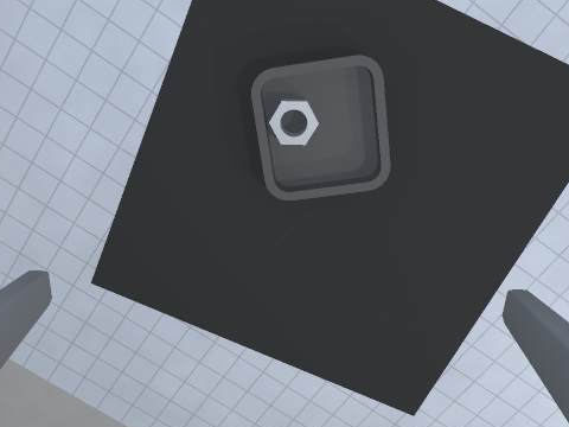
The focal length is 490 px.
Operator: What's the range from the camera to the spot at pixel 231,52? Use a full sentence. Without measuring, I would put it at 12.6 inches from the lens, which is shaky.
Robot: Seen from the camera, the spot at pixel 231,52 lies at a depth of 14.5 inches.
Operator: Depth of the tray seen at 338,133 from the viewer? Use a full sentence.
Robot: The tray seen at 338,133 has a depth from the camera of 15 inches.
